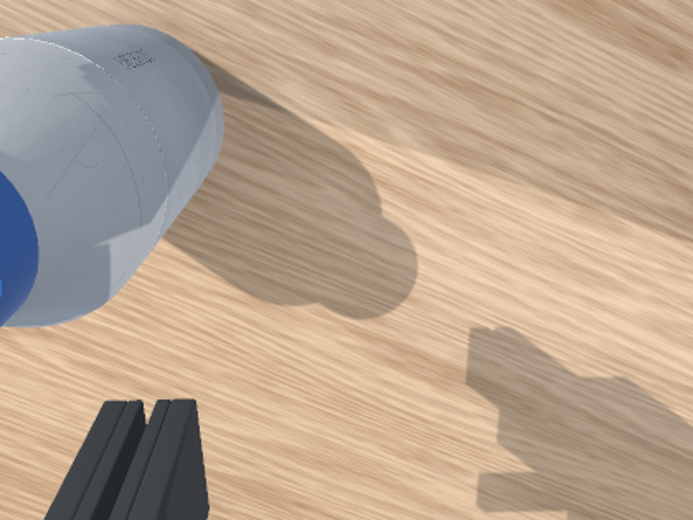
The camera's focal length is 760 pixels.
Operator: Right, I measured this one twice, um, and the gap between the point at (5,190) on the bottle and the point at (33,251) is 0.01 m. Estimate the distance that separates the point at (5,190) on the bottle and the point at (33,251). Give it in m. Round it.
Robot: 0.01 m
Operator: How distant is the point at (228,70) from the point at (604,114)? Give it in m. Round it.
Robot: 0.11 m
